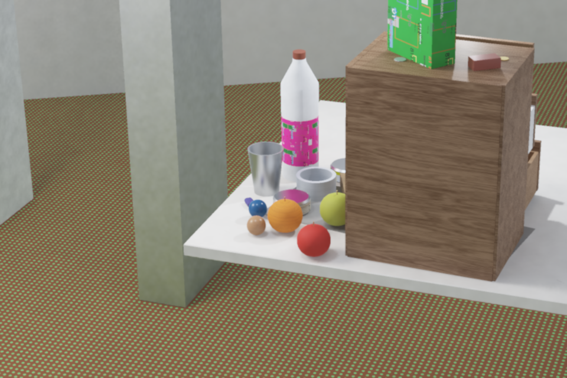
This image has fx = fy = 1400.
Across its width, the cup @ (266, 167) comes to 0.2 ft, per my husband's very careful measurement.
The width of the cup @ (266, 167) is 0.2 ft.
